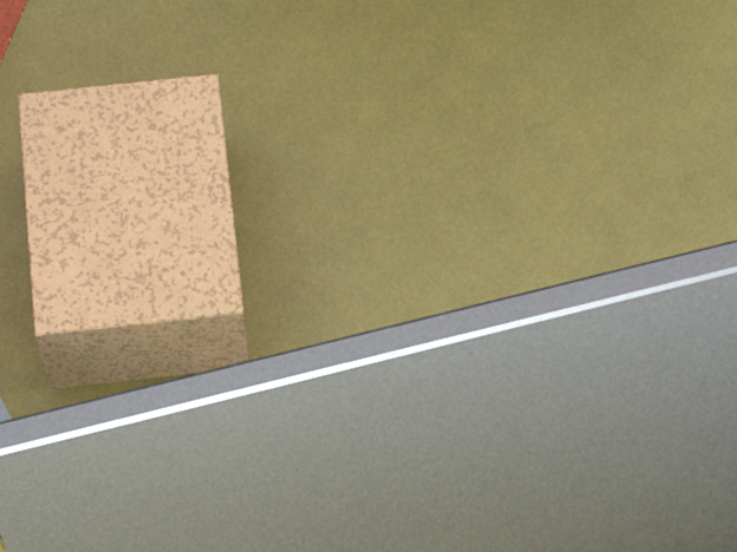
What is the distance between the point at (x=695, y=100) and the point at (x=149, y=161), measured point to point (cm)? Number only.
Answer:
27.5
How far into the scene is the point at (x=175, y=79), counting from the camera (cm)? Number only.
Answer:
110
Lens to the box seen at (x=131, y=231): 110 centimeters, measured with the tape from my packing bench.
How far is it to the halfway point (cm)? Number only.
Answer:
55
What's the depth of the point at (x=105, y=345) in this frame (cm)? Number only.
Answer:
109.9
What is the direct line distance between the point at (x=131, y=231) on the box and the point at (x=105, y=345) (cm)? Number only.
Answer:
5.3
